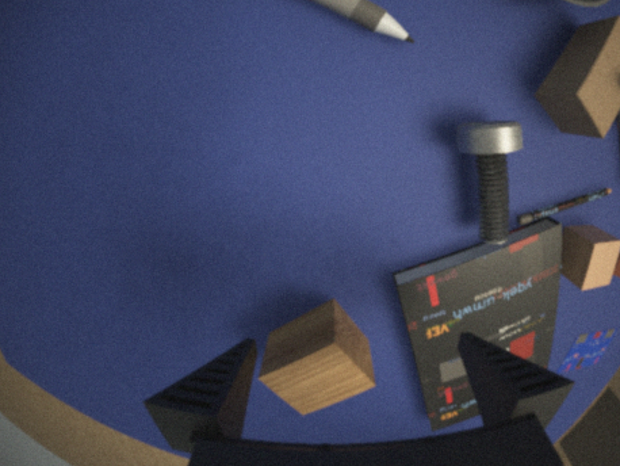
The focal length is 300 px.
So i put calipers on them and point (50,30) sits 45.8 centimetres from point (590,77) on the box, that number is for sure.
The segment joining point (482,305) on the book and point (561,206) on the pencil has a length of 11.2 centimetres.
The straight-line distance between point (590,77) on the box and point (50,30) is 45.8 centimetres.
